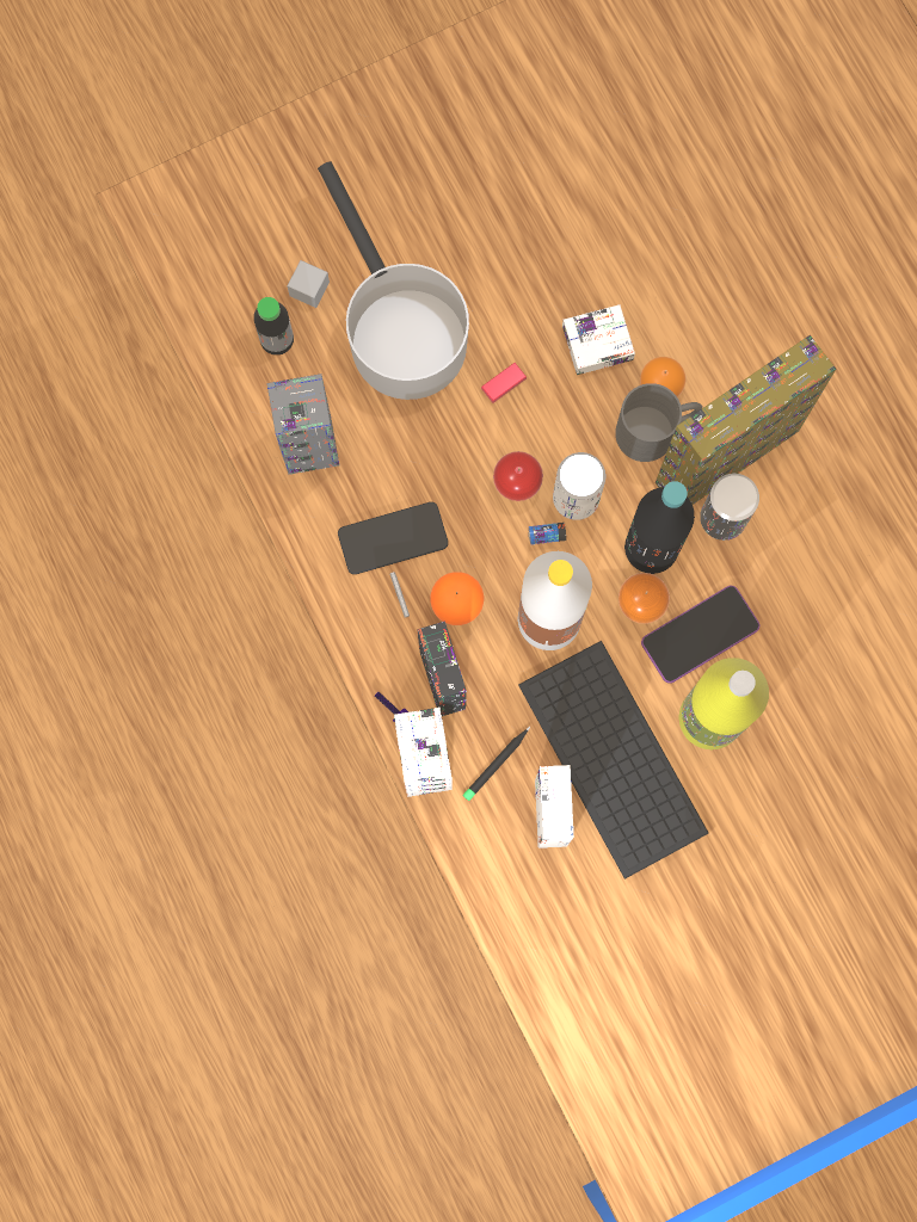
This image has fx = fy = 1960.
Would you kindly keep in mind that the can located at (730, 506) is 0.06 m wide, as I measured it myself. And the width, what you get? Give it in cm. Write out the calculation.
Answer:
Actual size = 6.0 cm (given)
No estimate is needed, so the answer is 6.0 cm.
